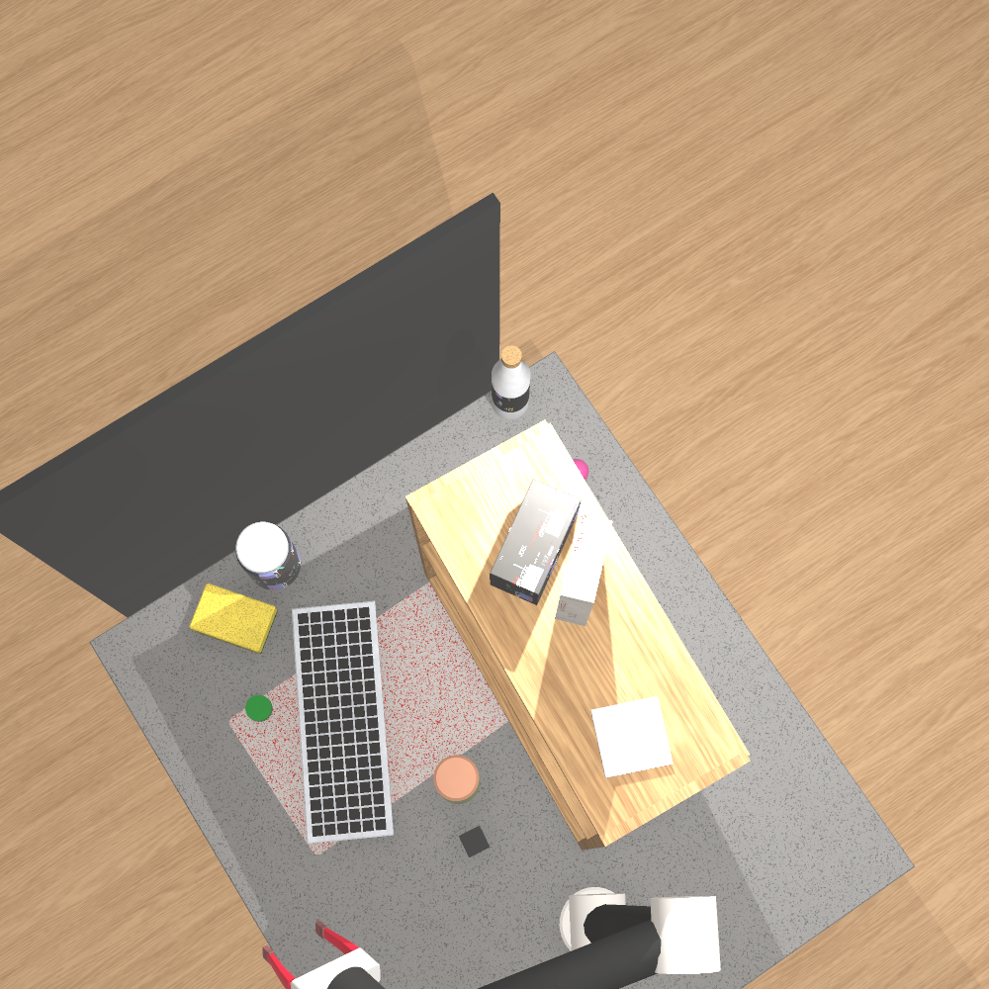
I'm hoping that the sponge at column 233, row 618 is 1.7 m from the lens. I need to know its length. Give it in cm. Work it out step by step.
Depth ≈ 232.8 cm
Edges: (198, 606), (269, 630)
Span in pixels = √((269 − 198)² + (630 − 606)²) = 75 px
Focal length ≈ 1510 px
Real span = depth × span in pixels ÷ focal length = 232.8 × 75 ÷ 1510 = 11.6 cm
